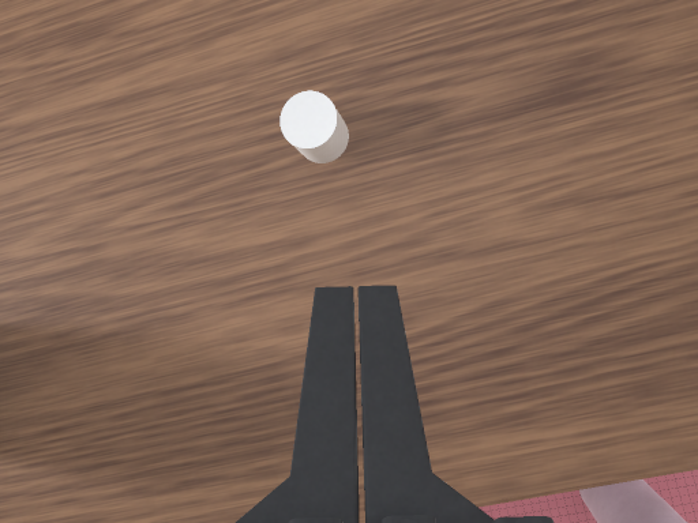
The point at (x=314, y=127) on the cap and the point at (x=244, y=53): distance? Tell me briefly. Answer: 57 mm
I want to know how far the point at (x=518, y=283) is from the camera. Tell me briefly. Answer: About 206 mm.
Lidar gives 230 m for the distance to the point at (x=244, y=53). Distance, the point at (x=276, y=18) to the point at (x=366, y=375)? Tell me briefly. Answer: They're about 180 mm apart.
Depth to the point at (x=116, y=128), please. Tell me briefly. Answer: Roughly 239 mm from the viewpoint.
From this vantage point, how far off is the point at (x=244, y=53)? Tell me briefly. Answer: 230 m can't be right. It looks like about 230 mm.
